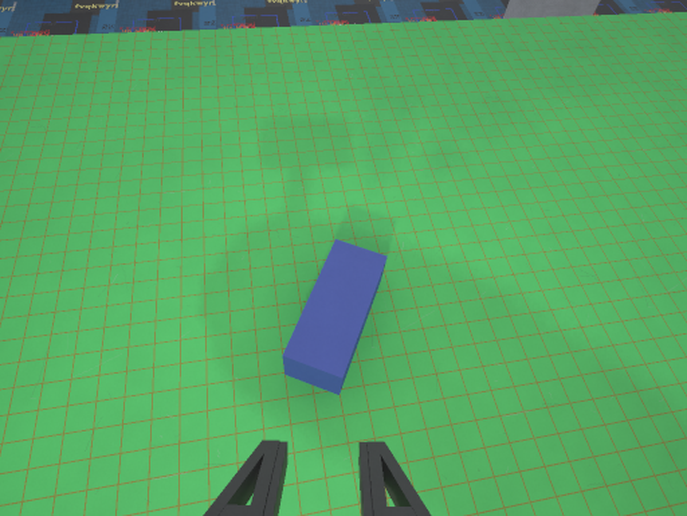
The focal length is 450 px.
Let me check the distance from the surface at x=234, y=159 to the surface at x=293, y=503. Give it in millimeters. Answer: around 237 millimeters
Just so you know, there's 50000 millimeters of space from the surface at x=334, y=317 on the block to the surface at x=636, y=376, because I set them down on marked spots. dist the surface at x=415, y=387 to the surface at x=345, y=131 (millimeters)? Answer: around 212 millimeters
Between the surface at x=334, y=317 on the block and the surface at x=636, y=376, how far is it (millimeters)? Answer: Roughly 185 millimeters. The 50000 millimeters figure must have the wrong number or unit.
